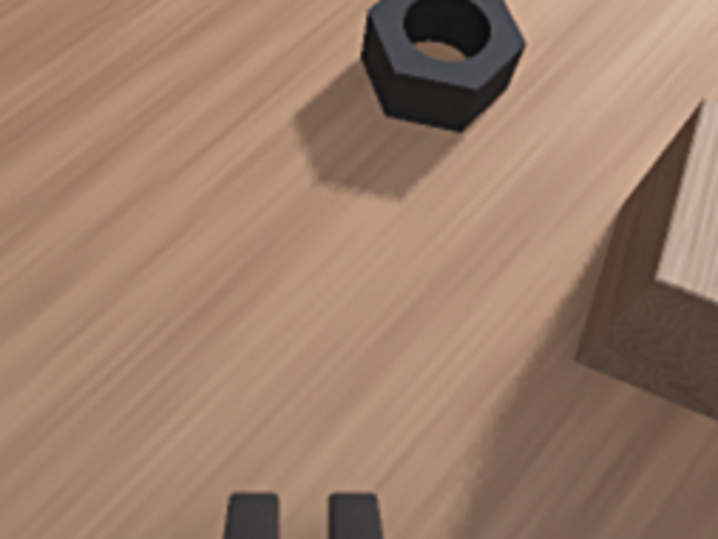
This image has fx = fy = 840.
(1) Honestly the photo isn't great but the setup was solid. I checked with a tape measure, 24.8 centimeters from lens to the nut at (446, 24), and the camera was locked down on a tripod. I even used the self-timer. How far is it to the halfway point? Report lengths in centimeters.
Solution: That comes to 12.4 centimeters.
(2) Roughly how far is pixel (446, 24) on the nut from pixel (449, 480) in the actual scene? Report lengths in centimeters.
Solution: In the real scene, pixel (446, 24) on the nut and pixel (449, 480) are separated by 13.1 centimeters, point to point.
